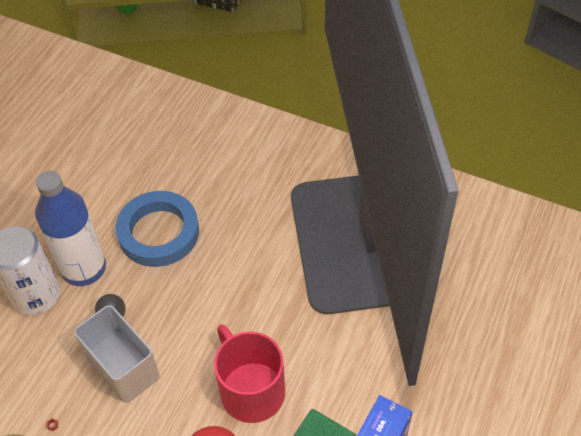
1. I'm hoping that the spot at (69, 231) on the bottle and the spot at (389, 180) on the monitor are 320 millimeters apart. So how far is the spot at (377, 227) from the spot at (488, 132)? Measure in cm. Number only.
139.2
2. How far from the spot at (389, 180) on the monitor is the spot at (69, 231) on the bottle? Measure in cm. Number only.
42.5
